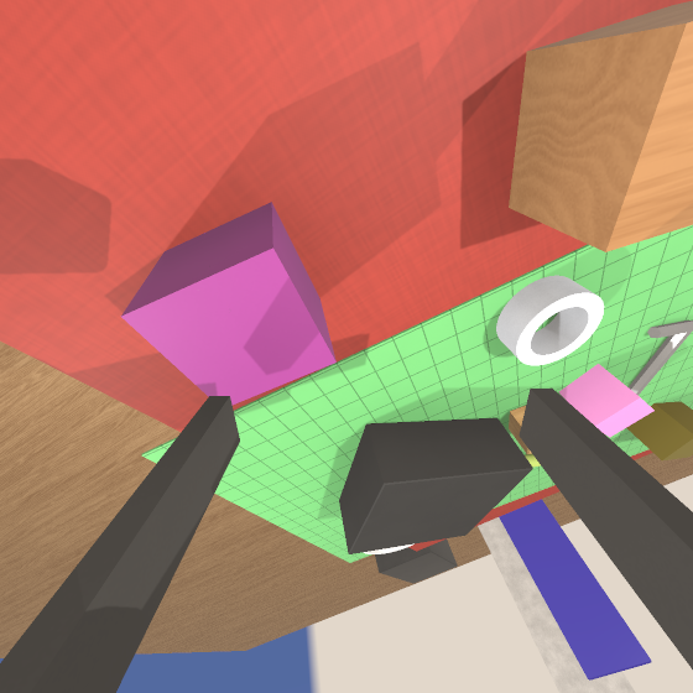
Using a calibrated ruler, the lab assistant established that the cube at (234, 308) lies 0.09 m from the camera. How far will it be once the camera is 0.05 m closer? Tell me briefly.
It works out to 0.04 m.
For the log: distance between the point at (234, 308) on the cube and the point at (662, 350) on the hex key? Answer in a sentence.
Measured in 3D, the distance from the point at (234, 308) on the cube to the point at (662, 350) on the hex key is 0.301 m.
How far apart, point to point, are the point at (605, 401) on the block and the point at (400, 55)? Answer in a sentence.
A straight line from the point at (605, 401) on the block to the point at (400, 55) would be 0.242 m long.
